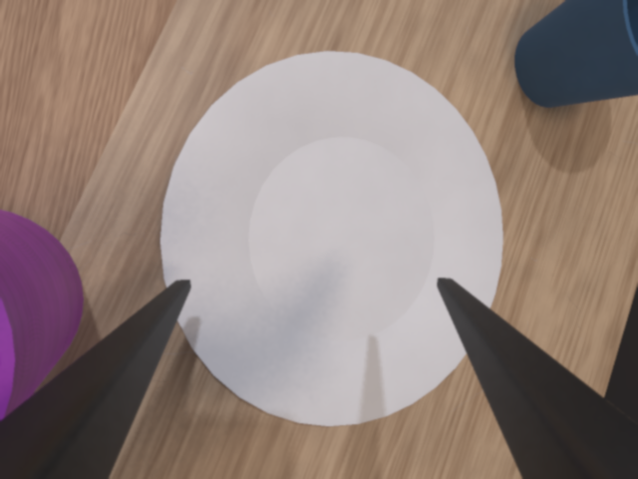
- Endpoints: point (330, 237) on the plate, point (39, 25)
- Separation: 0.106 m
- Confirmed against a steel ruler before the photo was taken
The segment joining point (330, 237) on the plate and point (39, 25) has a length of 0.106 m.
